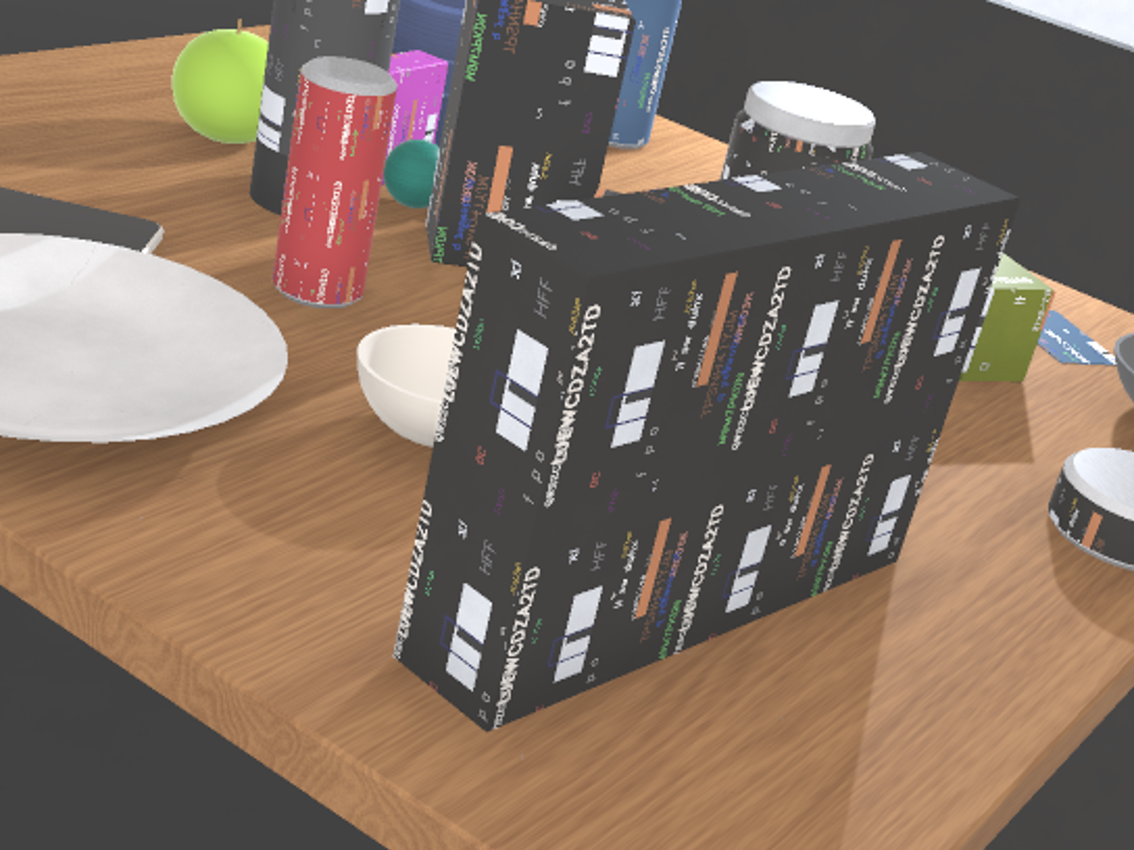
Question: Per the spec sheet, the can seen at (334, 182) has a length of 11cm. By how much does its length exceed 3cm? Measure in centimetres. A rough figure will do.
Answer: 8cm

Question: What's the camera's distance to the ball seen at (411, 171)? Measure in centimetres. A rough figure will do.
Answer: approx. 94cm

